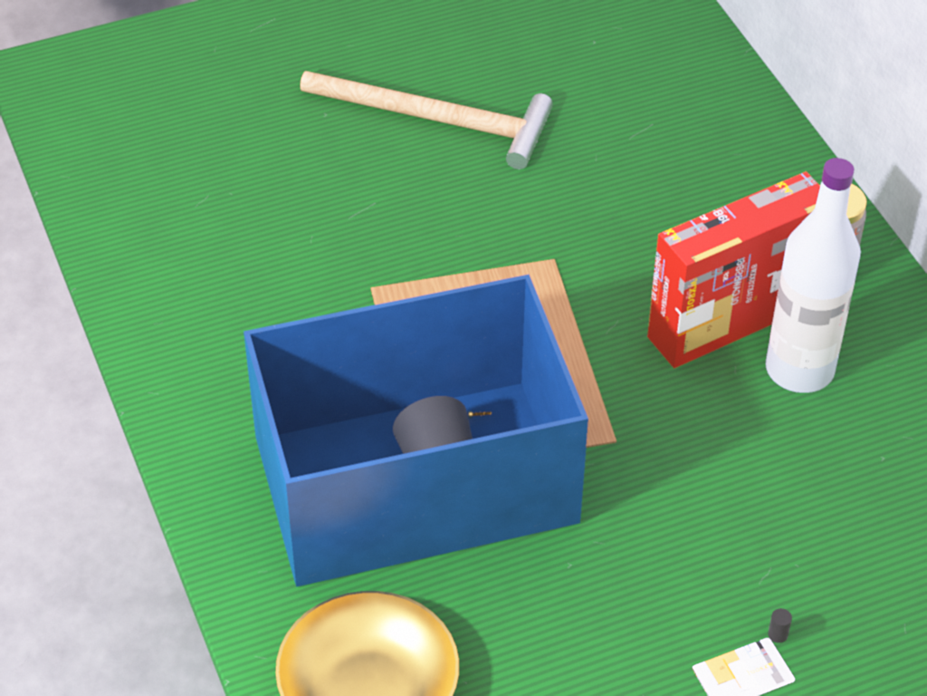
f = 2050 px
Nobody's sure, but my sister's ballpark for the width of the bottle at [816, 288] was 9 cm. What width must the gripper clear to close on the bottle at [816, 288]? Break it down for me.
Depth: about 212.9 cm
Opposite edges: (782, 267), (854, 282)
Size in pixels = sqrt((854 - 782)^2 + (282 - 267)^2) = 74 px
Real size = depth * size in pixels / focal length = 212.9 * 74 / 2050 = 7.7 cm
